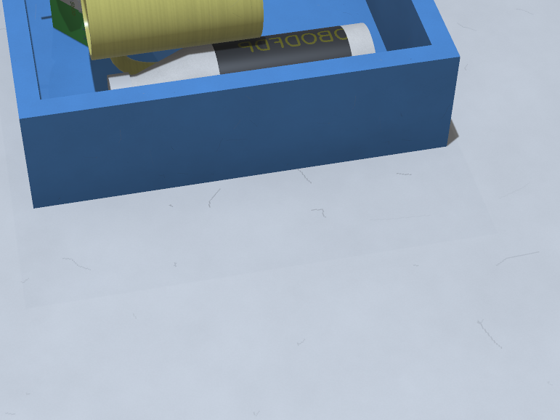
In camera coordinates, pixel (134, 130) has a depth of 32.1 in.
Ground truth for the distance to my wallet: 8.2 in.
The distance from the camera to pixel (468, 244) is 32.8 in.
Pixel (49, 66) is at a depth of 36.5 in.
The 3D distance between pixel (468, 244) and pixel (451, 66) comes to 4.2 in.
